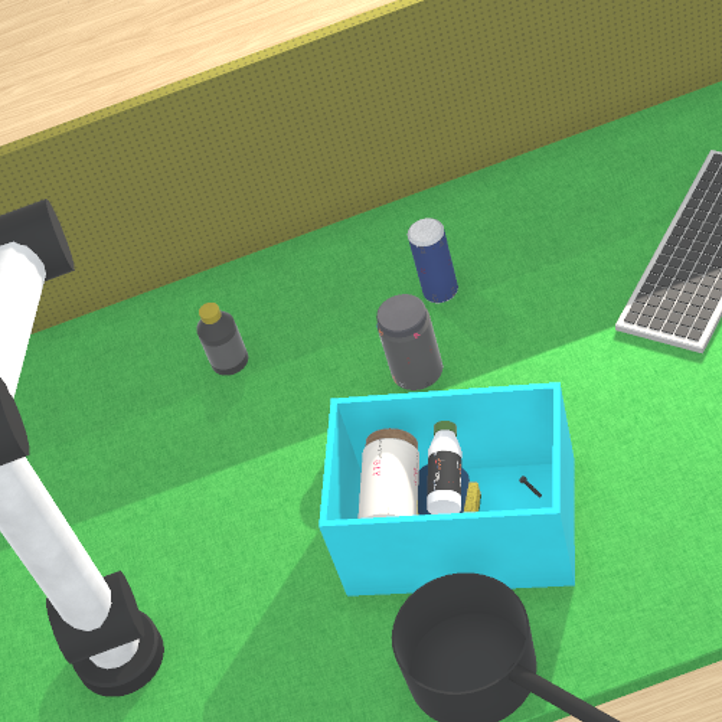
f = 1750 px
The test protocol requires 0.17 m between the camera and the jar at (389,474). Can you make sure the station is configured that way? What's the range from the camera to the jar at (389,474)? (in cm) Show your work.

True size ≈ 7.3 cm
Edge pixels: (362, 472), (418, 475)
Apparent size = √((418 − 362)² + (475 − 472)²) = 56 px
Depth = focal length × true size / apparent size = 1750 × 7.3 / 56 = 228.1 cm
